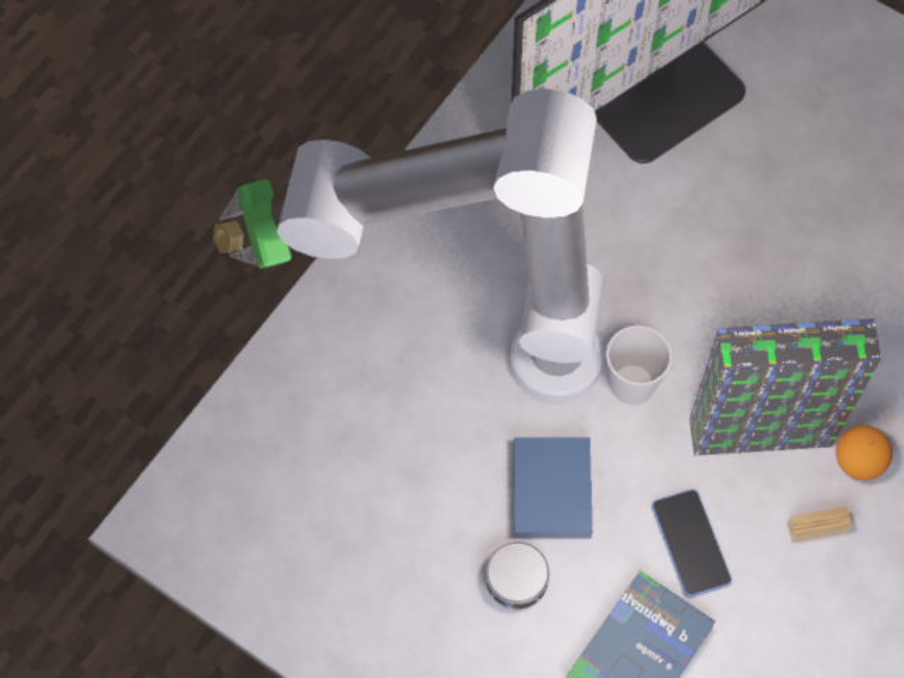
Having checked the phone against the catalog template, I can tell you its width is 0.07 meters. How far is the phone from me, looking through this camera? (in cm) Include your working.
Real size ≈ 7.0 cm (from the question)
Endpoints: (669, 551), (714, 534)
Size in the image = √((714 − 669)² + (551 − 534)²) = 48 px
Focal length ≈ 1660 px
Distance from the camera = focal length × real size ÷ size in the image = 1660 × 7.0 ÷ 48 = 242.1 cm
